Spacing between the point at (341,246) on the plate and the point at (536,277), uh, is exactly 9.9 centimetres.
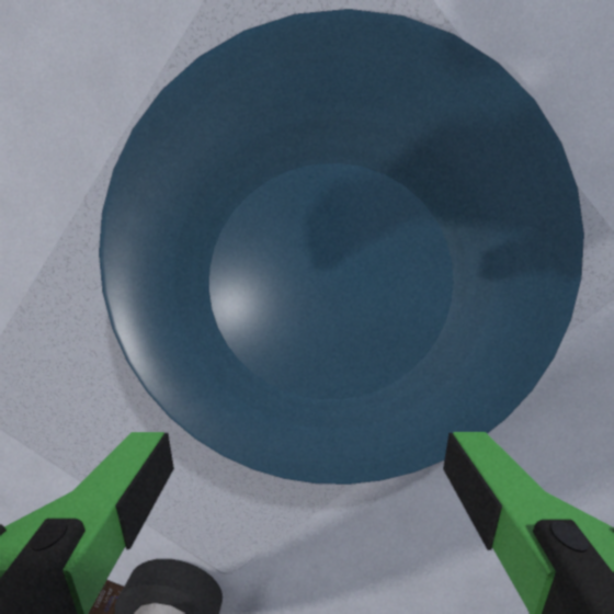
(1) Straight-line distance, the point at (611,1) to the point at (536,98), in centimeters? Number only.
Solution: 4.2
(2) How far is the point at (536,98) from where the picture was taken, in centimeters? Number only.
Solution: 13.7
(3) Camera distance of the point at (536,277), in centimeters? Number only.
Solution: 14.4
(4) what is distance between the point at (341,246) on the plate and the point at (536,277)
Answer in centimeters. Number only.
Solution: 9.9
